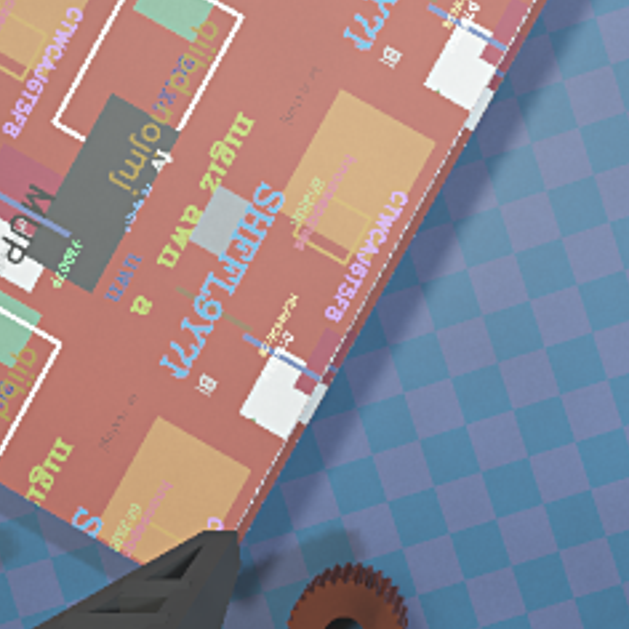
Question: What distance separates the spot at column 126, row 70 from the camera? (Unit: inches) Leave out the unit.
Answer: 6.4

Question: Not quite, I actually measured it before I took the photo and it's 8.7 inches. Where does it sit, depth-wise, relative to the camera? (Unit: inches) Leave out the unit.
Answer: 8.7

